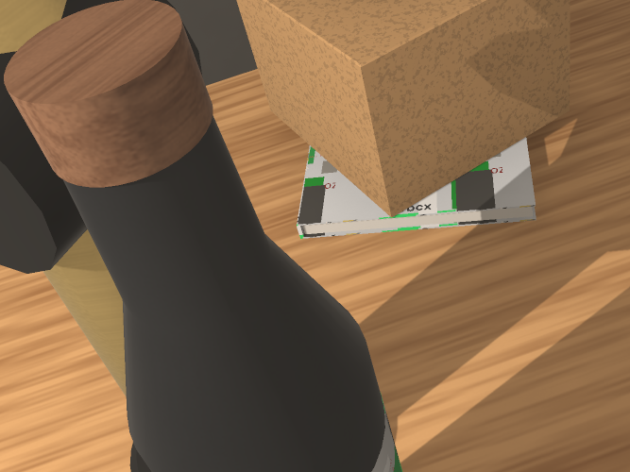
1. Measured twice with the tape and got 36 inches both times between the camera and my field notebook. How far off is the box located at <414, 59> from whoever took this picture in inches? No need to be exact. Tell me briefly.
14 inches, roughly.
